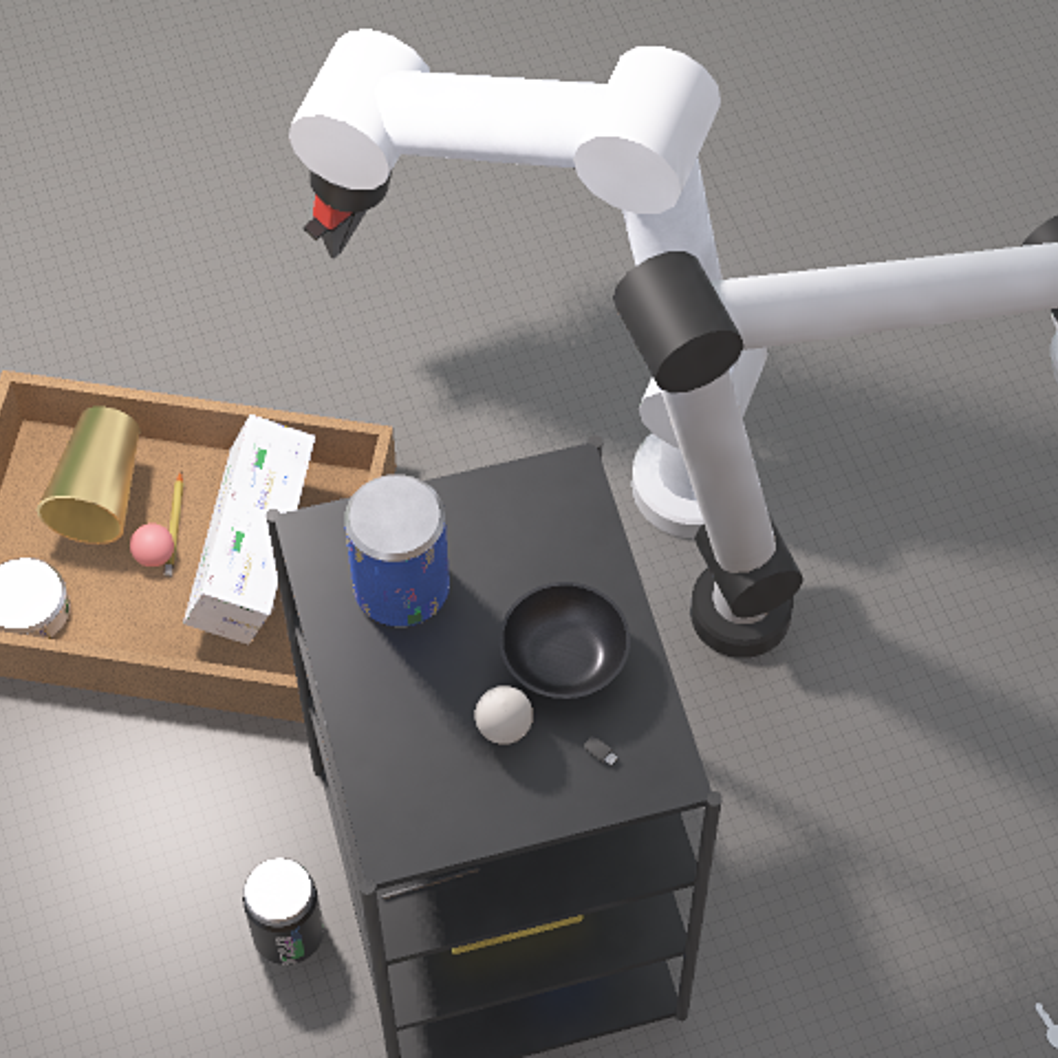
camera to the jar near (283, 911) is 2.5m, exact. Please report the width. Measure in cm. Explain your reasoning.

Depth ≈ 250.0 cm (from the question)
Opposite edges: (247, 920), (318, 902)
Size in the image = √((318 − 247)² + (920 − 902)²) = 73 px
Focal length ≈ 2470 px
True size = depth × size in the image ÷ focal length = 250.0 × 73 ÷ 2470 = 7.4 cm
